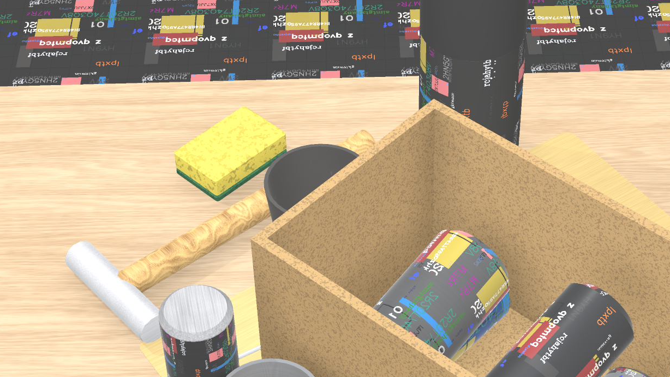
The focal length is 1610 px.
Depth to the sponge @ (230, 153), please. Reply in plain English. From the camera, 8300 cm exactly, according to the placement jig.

That 8300 cm doesn't fit this picture. I'd estimate 141.5 cm.

